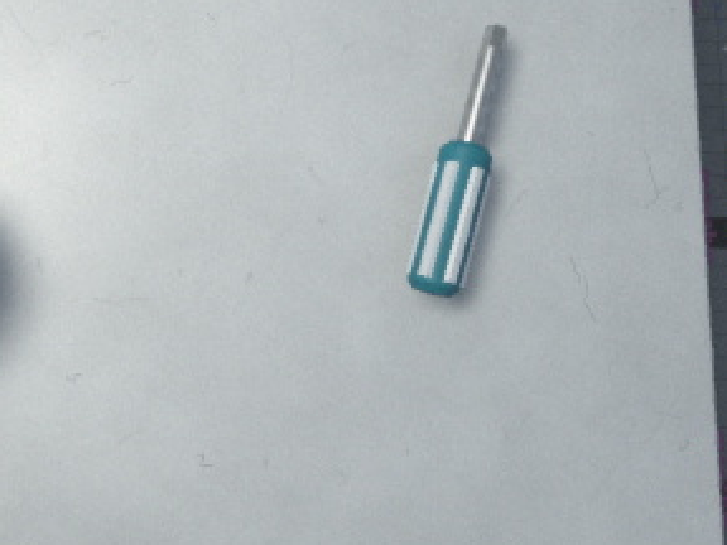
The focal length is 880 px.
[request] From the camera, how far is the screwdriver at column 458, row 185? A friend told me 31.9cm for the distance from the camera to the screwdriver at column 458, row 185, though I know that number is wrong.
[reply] 35.5cm
